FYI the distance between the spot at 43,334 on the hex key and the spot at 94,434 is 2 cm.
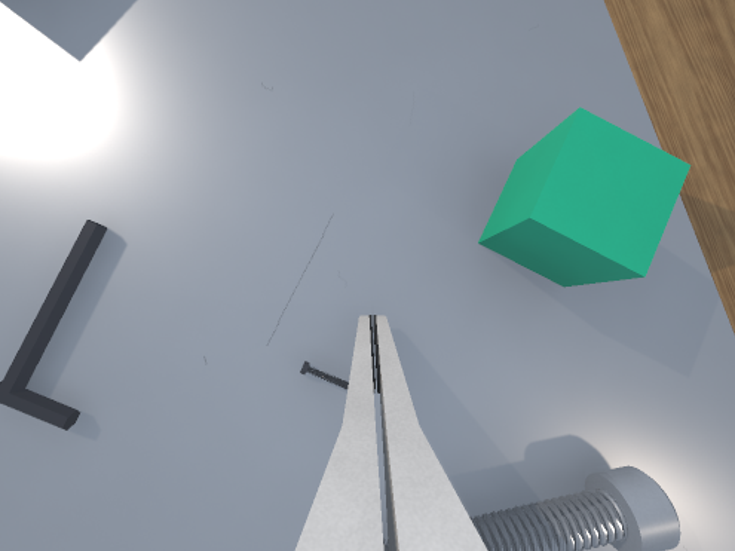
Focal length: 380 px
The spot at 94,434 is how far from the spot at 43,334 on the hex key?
2 cm
